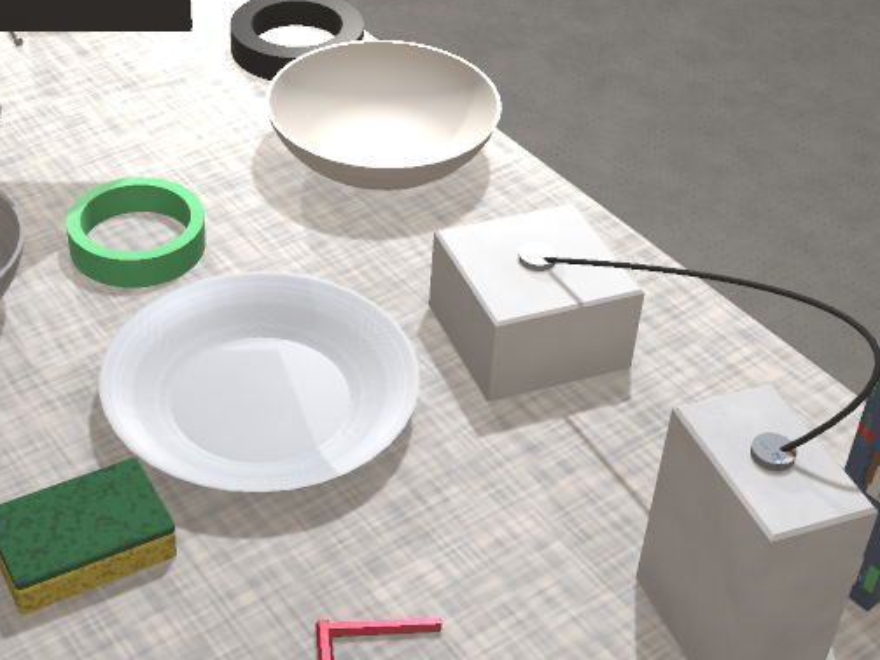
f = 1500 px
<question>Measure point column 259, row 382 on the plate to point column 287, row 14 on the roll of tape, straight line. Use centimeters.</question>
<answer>44.7</answer>
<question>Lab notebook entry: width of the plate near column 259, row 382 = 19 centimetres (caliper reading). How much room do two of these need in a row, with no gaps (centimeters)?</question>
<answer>38</answer>
